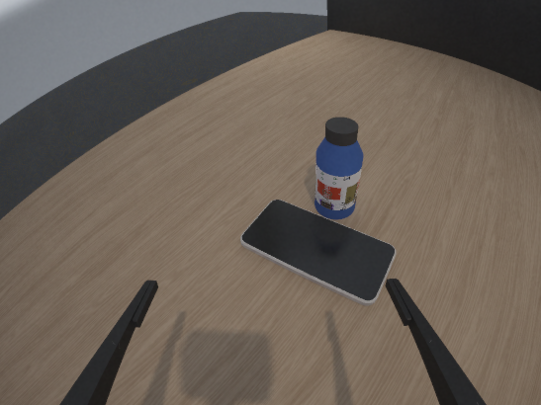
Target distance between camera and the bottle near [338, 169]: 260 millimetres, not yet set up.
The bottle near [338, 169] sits 257 millimetres from the camera.
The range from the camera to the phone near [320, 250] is 271 millimetres.
